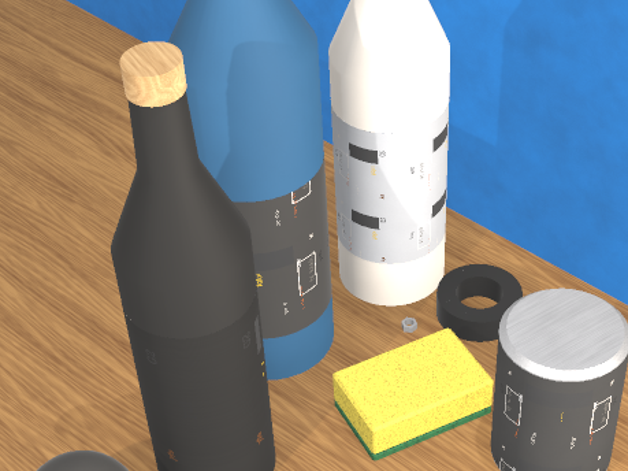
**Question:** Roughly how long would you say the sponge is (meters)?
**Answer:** 0.093

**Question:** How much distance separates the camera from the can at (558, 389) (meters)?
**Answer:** 0.723

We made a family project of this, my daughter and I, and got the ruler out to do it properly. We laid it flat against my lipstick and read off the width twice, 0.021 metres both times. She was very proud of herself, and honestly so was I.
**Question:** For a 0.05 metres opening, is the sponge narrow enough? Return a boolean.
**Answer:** False

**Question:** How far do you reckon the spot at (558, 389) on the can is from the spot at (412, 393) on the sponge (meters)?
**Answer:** 0.12

